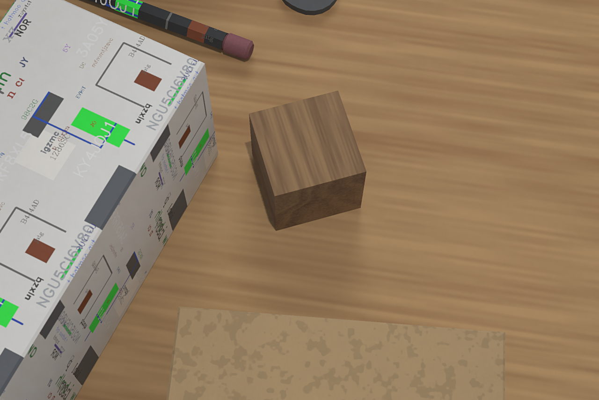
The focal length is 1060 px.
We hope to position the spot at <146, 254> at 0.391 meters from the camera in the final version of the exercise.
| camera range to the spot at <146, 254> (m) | 0.374 |
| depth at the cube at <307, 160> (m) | 0.369 |
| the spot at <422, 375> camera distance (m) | 0.338 |
